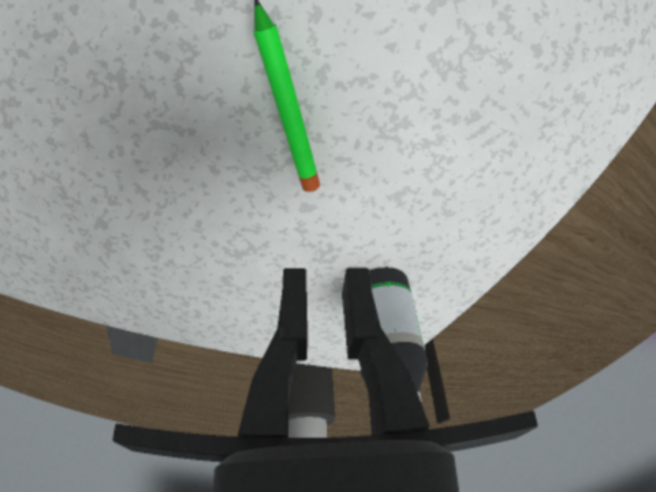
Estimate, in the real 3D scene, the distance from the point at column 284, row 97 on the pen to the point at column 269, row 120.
2.3 cm
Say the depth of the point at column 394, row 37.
15.2 cm
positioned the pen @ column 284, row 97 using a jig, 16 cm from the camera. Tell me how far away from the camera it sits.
16 cm
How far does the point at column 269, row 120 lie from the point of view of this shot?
18 cm
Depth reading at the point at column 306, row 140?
18.1 cm
